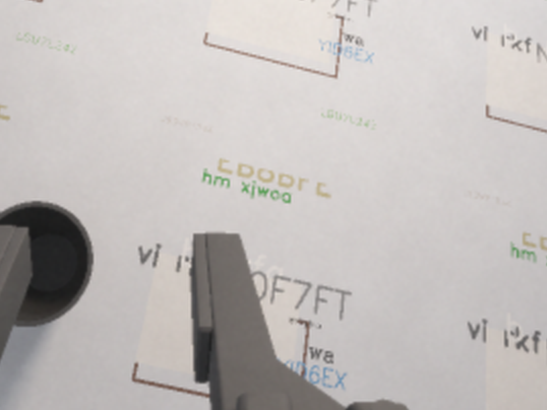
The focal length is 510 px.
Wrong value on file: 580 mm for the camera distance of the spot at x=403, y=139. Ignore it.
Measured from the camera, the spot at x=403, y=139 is 511 mm away.
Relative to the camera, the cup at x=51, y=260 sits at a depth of 392 mm.
